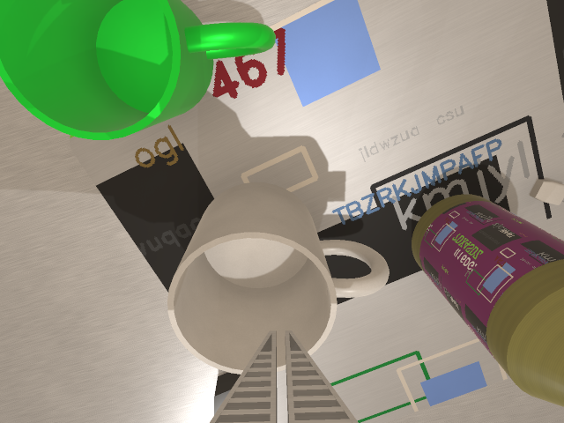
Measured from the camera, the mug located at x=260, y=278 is 0.262m away.
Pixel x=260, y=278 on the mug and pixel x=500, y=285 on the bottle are 0.152m apart.
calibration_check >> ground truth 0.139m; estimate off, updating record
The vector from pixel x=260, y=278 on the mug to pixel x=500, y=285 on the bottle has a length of 0.139m.
